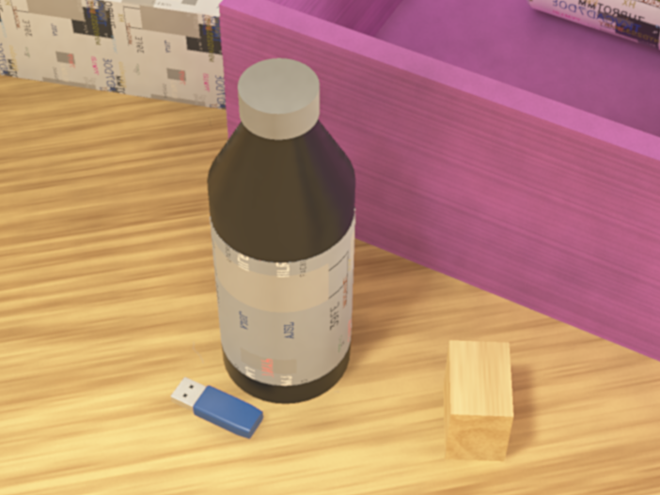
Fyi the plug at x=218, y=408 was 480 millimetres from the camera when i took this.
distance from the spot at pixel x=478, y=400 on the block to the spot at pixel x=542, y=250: 68 millimetres.
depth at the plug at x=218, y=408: 480 millimetres.
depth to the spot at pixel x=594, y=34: 620 millimetres.
